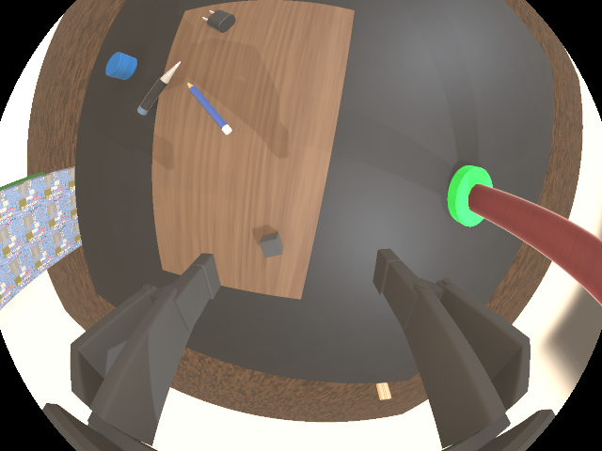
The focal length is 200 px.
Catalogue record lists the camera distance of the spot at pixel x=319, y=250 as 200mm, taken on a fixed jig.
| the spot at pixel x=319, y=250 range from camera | 200mm |
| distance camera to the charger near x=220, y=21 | 98mm |
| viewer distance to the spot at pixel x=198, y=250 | 200mm |
